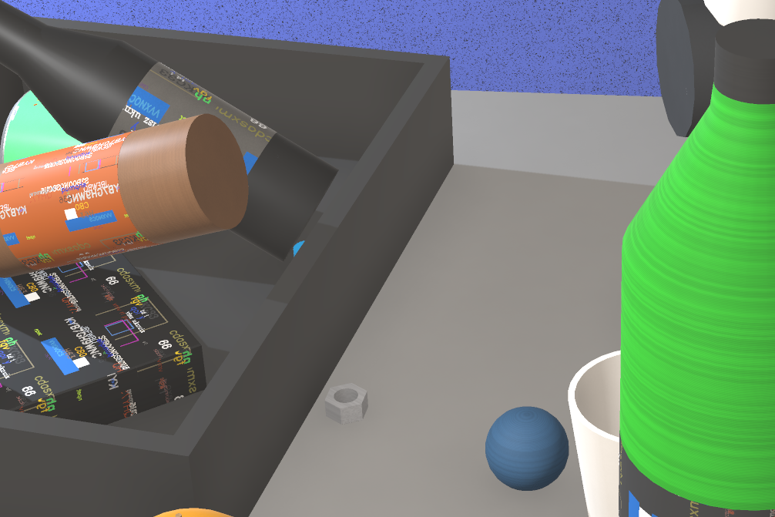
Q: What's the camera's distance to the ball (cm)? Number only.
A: 85.9
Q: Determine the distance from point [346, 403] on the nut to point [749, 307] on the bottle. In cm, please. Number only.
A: 38
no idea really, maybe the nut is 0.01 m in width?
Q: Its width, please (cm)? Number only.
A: 2.2
